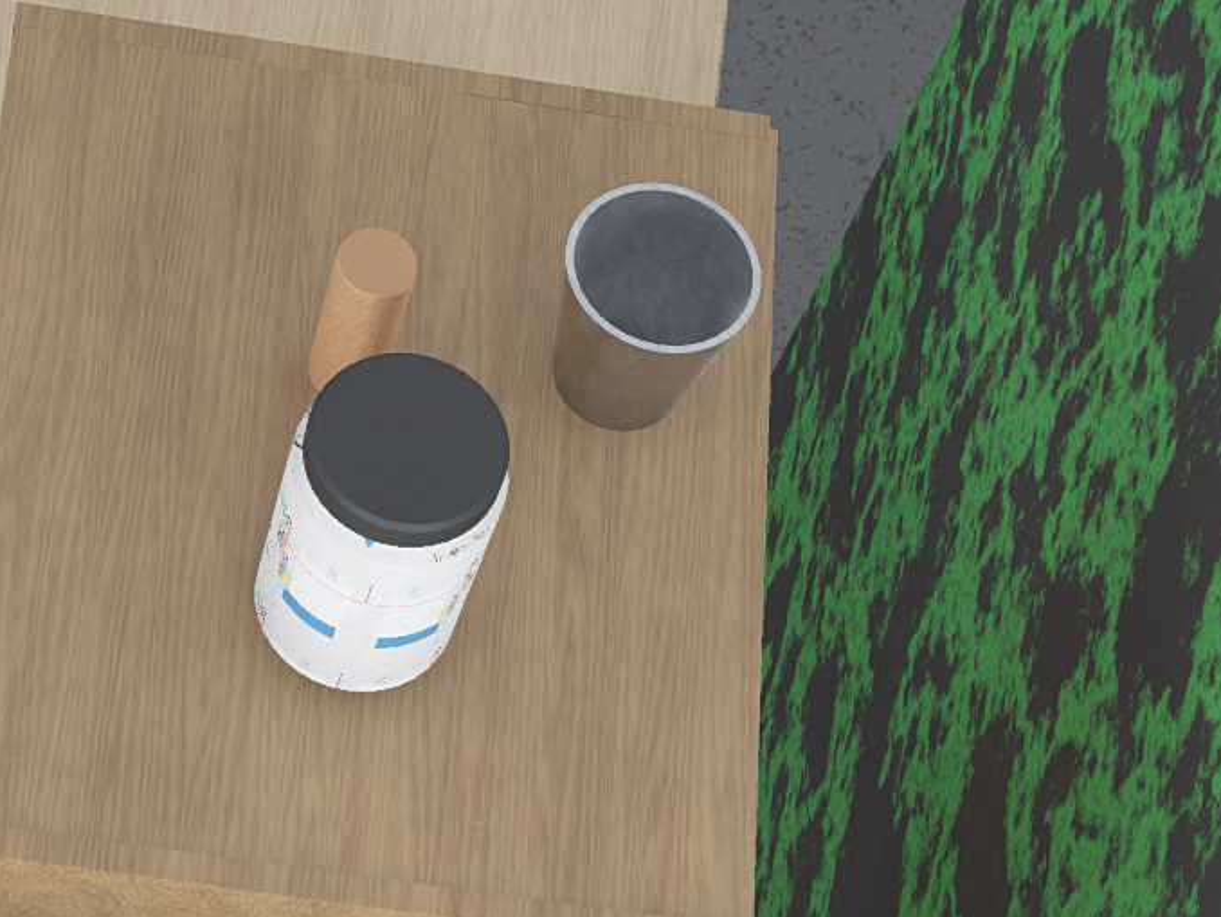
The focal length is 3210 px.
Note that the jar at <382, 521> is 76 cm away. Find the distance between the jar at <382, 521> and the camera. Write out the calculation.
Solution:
Distance from the camera ≈ 76.0 cm, as given
So the depth is 76.0 cm.
